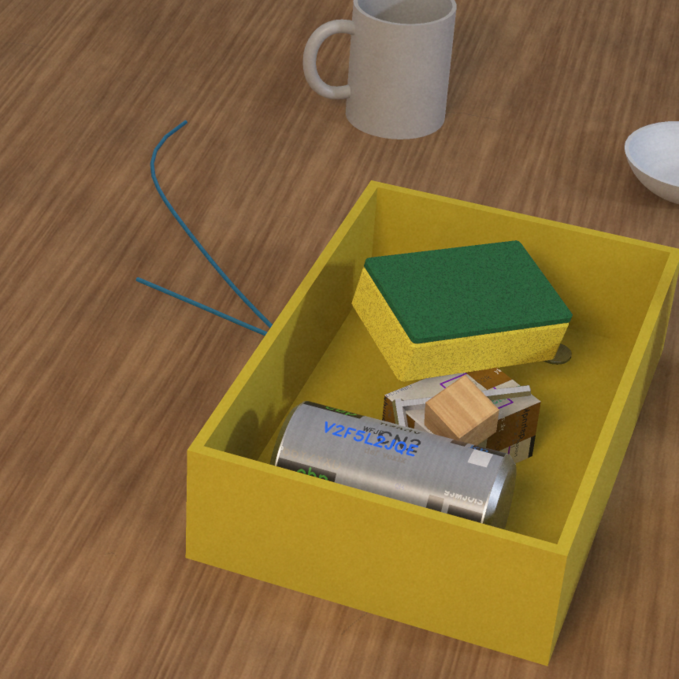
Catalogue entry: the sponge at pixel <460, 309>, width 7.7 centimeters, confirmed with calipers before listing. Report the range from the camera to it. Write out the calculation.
True size = 7.7 cm (as stated)
Edge pixels: (453, 247), (471, 371)
Apparent size = √((471 - 453)² + (371 - 247)²) = 125 px
Focal length ≈ 1820 px
Distance from the camera = focal length · true size / apparent size = 1820 · 7.7 / 125 = 112.1 cm
